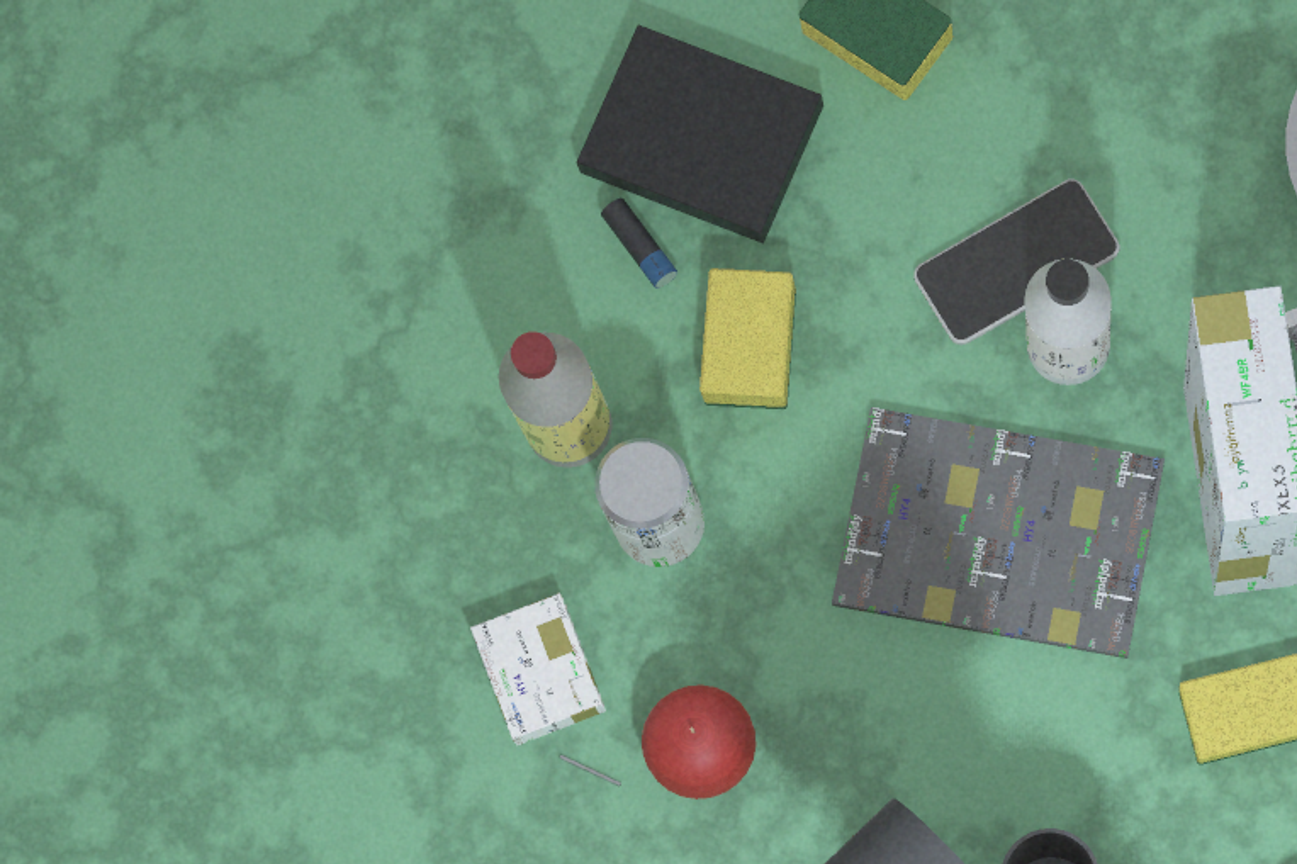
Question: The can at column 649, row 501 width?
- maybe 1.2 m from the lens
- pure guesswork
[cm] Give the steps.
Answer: Depth ≈ 262.7 cm
Edges: (610, 522), (689, 482)
Apparent size = √((689 − 610)² + (522 − 482)²) = 89 px
Focal length ≈ 3750 px
Actual size = depth × apparent size ÷ focal length = 262.7 × 89 ÷ 3750 = 6.2 cm
